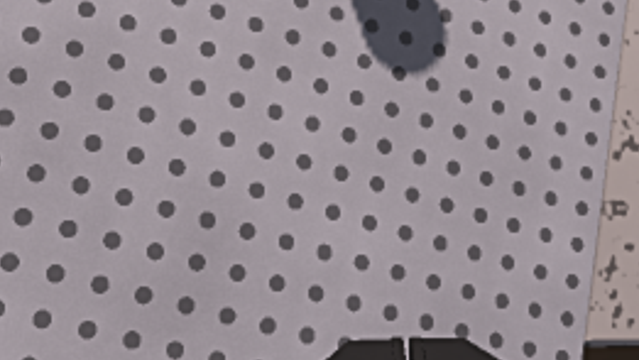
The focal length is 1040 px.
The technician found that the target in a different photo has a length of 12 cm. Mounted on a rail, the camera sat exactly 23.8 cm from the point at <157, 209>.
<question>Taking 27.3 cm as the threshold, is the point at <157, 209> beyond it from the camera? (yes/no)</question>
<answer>No</answer>
